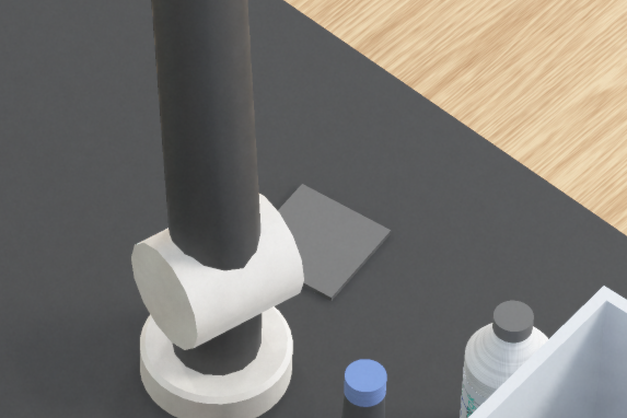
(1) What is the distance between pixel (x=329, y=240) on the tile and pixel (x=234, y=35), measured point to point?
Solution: My estimate is 0.41 m.
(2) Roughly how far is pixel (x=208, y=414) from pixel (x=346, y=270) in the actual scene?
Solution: My estimate is 0.19 m.
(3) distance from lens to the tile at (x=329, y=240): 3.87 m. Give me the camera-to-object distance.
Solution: Based on your figure, 3.87 m.
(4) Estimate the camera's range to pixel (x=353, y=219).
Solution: The depth is 3.88 m.
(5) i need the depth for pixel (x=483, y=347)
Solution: The depth is 3.65 m.
